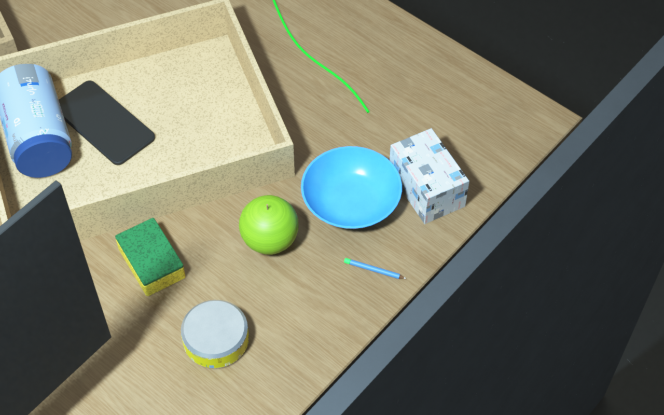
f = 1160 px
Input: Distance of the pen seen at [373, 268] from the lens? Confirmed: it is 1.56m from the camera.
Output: 1.56m
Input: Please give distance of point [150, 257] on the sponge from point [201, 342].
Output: roughly 0.15m
